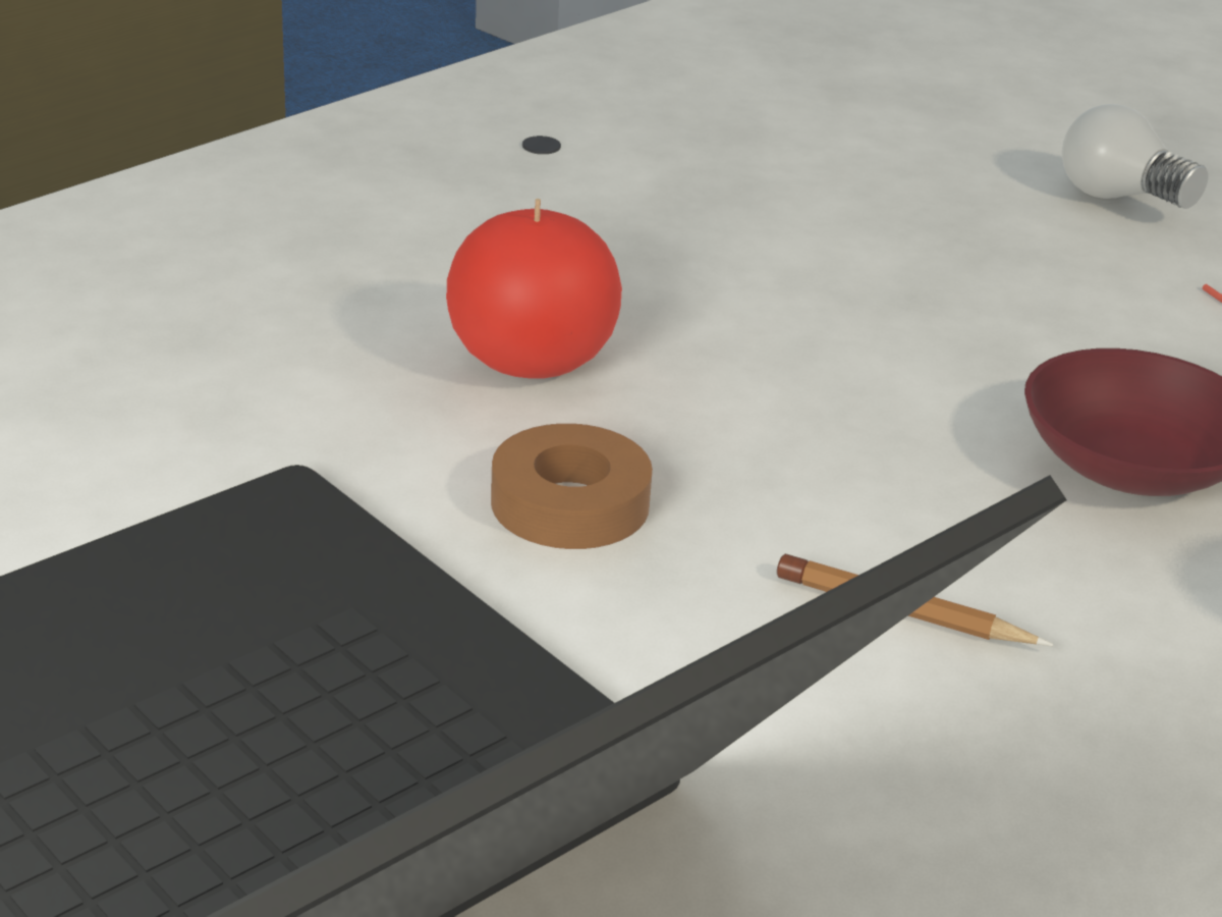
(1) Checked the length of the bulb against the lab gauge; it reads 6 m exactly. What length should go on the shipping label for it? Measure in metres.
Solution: 6 m can't be right. It looks like about 0.073 m.
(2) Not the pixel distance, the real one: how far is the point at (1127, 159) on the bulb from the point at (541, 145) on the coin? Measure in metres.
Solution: It's about 0.328 m.
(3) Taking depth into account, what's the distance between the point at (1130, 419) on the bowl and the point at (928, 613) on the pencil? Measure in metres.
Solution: I'd say 0.194 m.
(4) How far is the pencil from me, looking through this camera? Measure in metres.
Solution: Estimated at 0.773 m.
